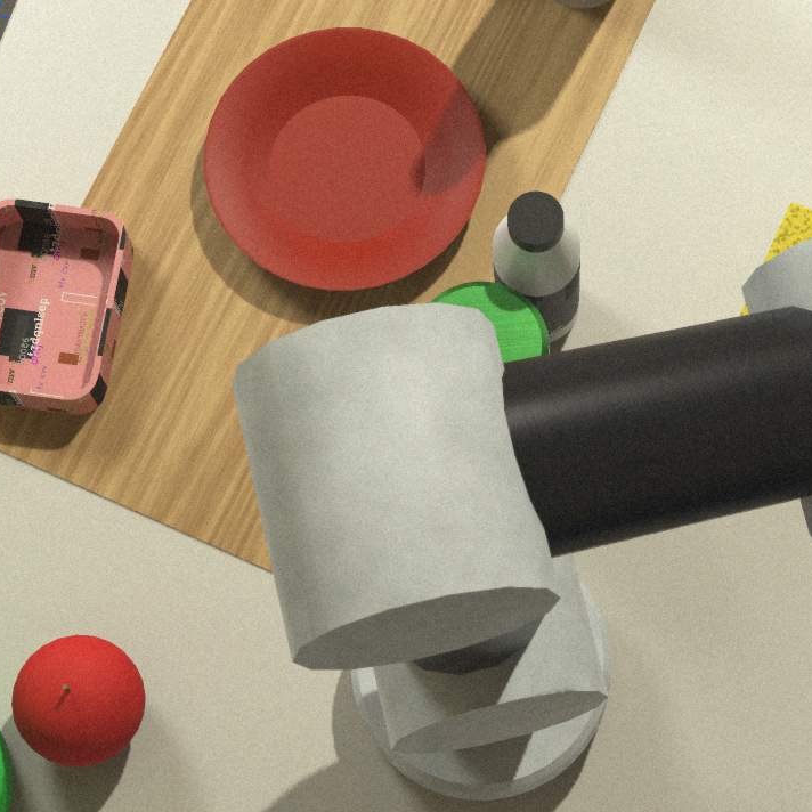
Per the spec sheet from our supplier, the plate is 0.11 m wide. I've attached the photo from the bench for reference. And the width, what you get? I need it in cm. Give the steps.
True span = 11.0 cm (as stated)
Answer: 11.0 cm
